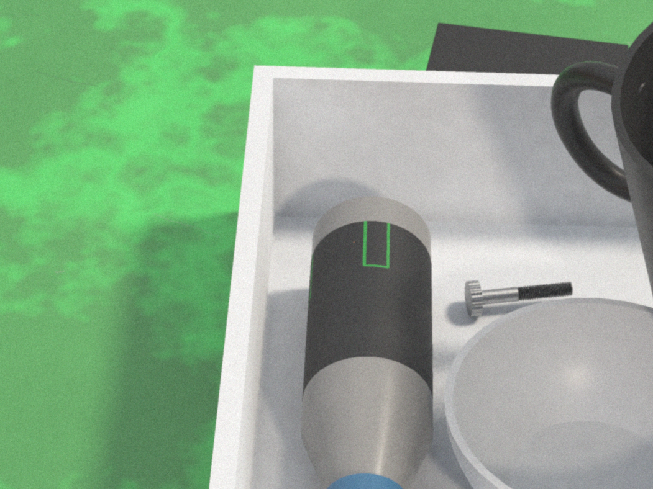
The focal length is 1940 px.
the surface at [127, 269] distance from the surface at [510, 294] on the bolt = 6.2 inches
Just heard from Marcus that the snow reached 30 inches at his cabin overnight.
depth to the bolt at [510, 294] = 30.3 inches
